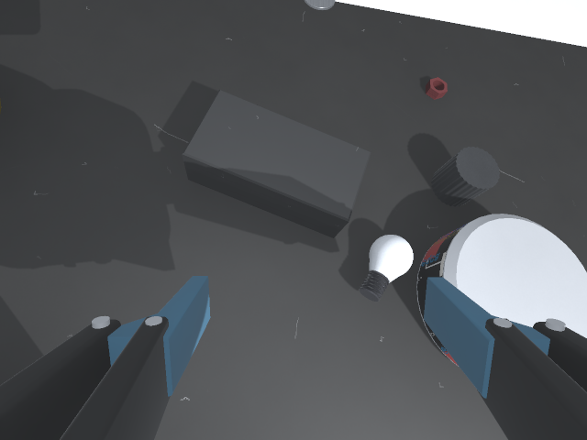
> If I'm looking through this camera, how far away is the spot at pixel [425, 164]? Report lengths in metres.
0.231
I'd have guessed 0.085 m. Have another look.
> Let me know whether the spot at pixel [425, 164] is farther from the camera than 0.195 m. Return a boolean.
True
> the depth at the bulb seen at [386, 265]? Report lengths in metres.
0.181
